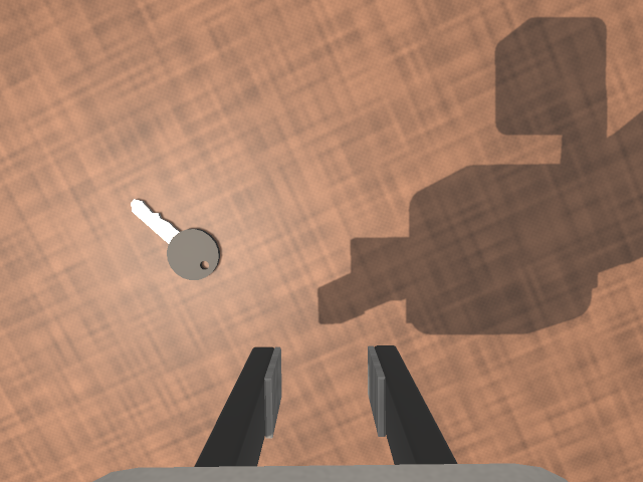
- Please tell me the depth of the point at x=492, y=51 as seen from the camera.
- Estimated at 0.182 metres.
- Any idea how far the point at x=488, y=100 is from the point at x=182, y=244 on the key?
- 0.146 metres
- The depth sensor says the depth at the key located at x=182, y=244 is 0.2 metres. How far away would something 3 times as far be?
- That would be 0.6 metres.
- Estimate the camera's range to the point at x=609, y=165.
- 0.195 metres.
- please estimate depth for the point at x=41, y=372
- That's 0.213 metres.
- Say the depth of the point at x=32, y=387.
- The camera is 0.214 metres from the point at x=32, y=387.
